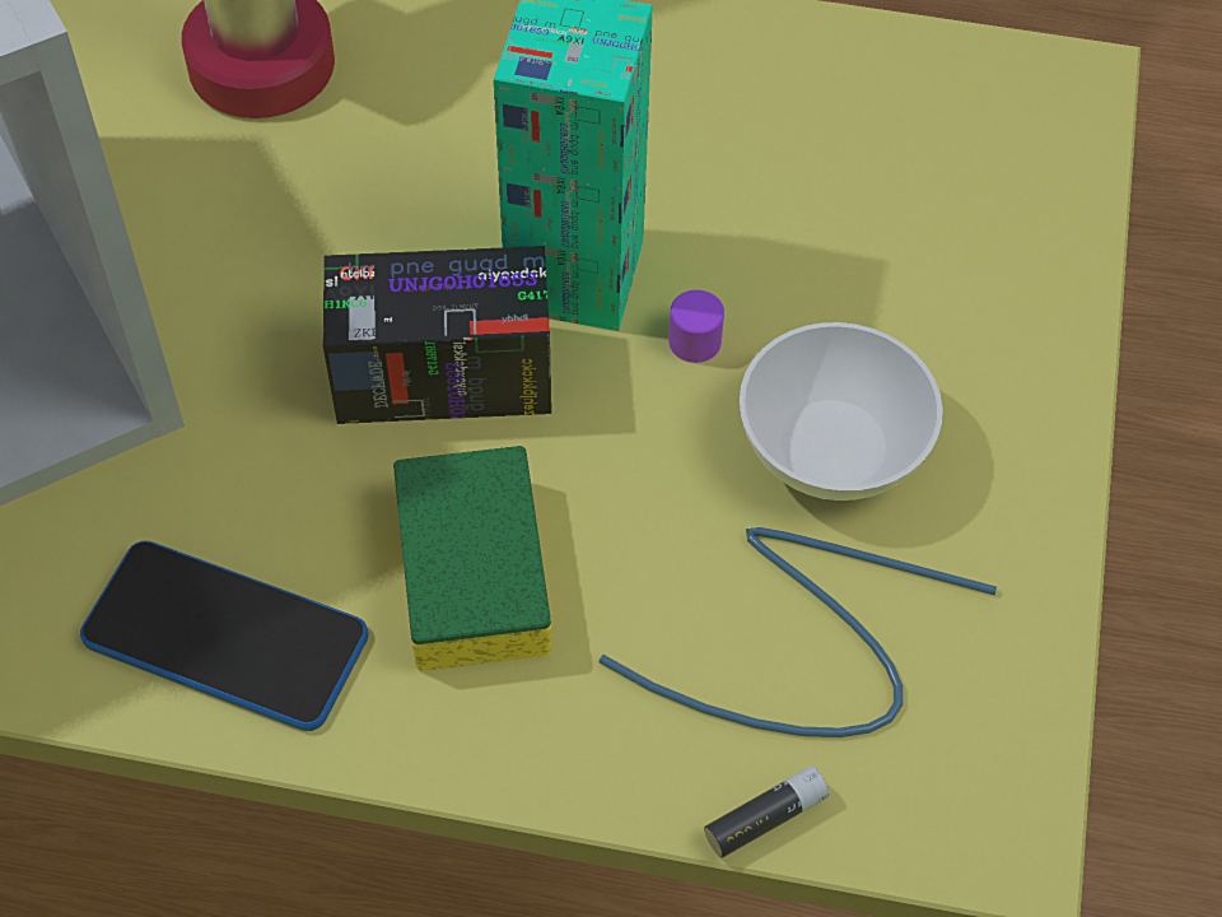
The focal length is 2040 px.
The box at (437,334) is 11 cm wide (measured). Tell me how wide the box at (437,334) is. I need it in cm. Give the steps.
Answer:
Physical size = 11.0 cm (as stated)
No estimate is needed, so the answer is 11.0 cm.
